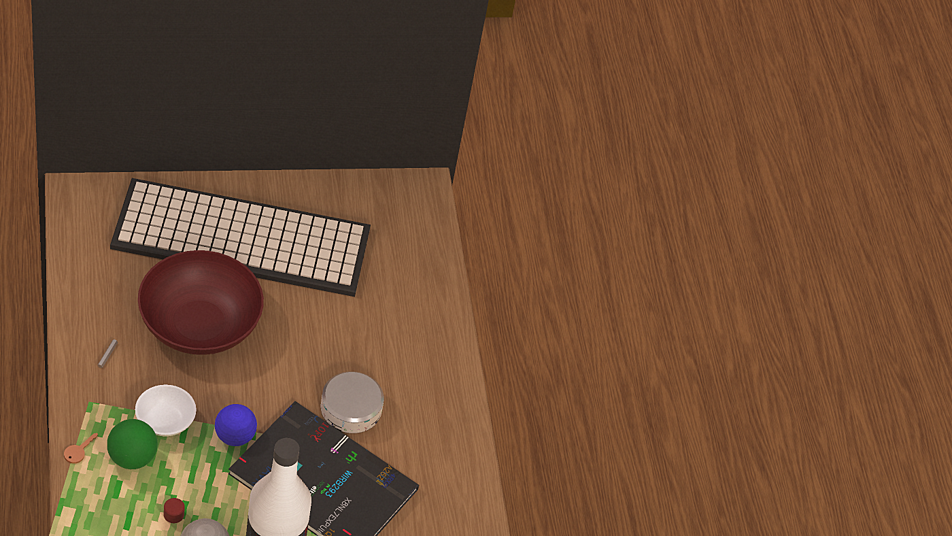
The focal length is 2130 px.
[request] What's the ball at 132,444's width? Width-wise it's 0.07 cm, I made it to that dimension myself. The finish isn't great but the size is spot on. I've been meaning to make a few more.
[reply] That 0.07 cm doesn't fit this picture. I'd estimate 0.07 metres.
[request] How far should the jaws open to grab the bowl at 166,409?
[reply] Close to 0.08 metres.
